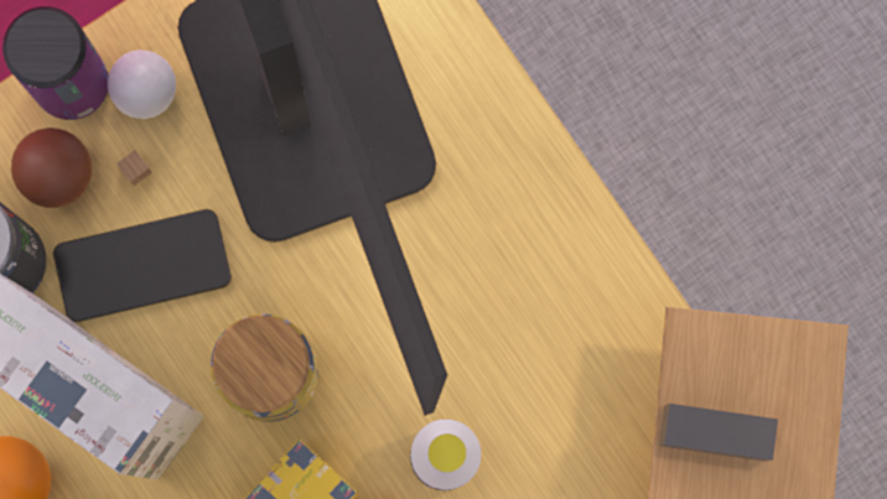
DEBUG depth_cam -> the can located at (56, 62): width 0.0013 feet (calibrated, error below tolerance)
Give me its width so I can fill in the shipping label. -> About 0.2 feet, going by the photo. Is 0.0013 feet a typo?
